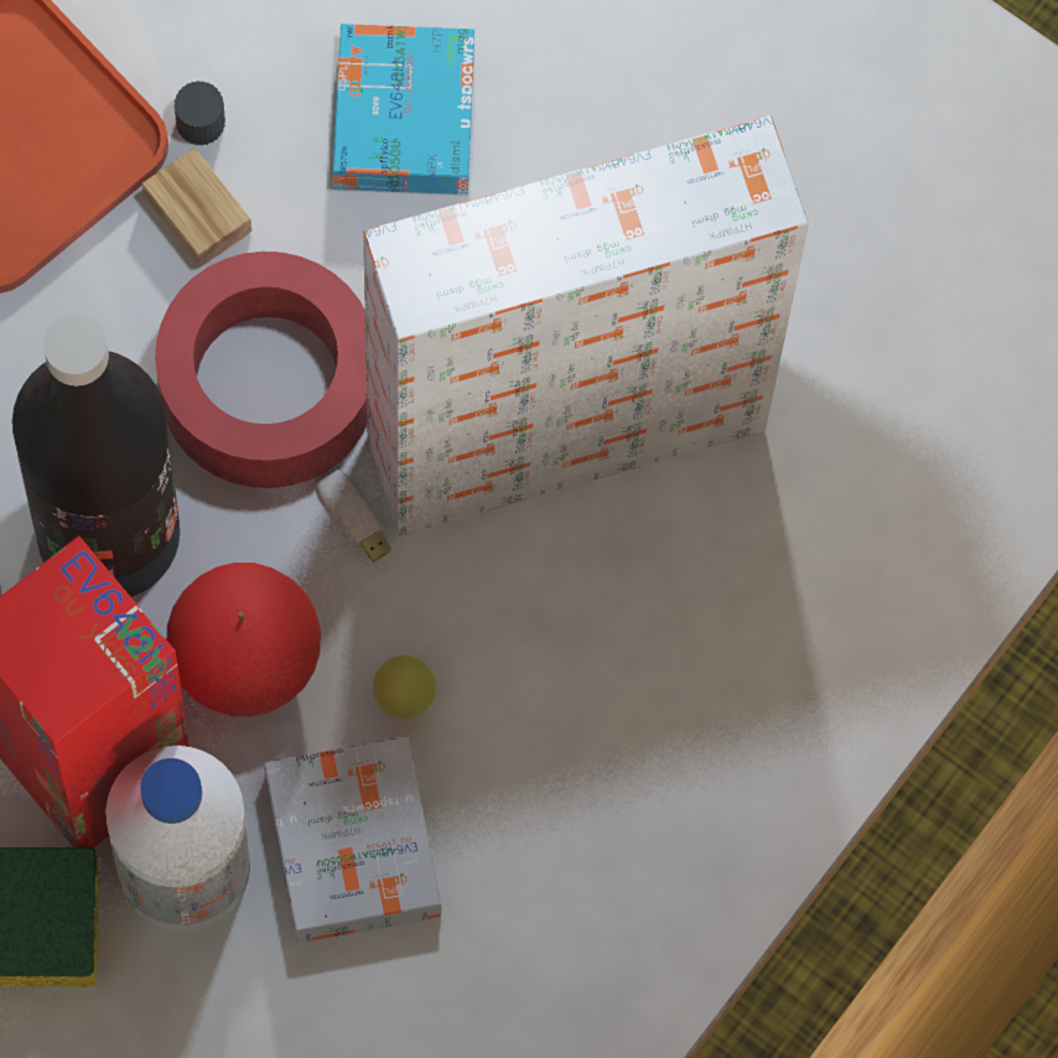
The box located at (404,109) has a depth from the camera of 9.3 feet.
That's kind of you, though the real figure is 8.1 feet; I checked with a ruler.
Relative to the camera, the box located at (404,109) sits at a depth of 8.1 feet.
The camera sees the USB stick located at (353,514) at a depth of 8 feet.
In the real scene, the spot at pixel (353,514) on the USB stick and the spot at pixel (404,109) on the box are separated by 0.6 feet, point to point.
